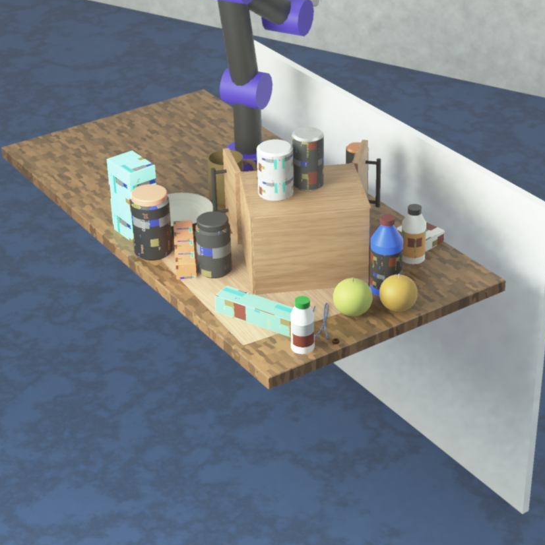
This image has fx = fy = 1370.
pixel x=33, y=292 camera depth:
4.24 m
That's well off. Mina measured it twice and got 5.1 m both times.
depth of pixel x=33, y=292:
5.1 m
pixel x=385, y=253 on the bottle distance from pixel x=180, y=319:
1.67 m
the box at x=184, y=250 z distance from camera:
3.58 m
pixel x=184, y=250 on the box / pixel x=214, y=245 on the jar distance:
0.13 m
